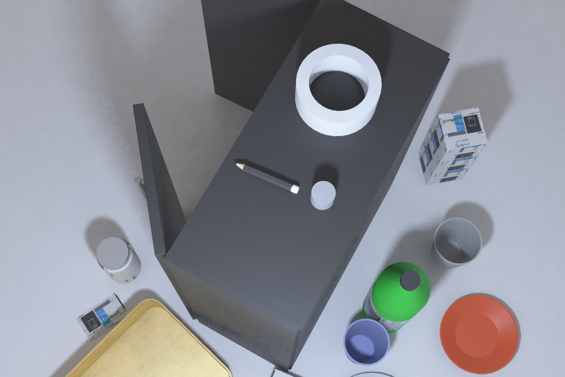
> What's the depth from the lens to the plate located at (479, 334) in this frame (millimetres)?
1655
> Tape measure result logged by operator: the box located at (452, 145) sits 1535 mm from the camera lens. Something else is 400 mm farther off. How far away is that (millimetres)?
1935
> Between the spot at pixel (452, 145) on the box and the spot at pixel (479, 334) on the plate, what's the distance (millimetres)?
374
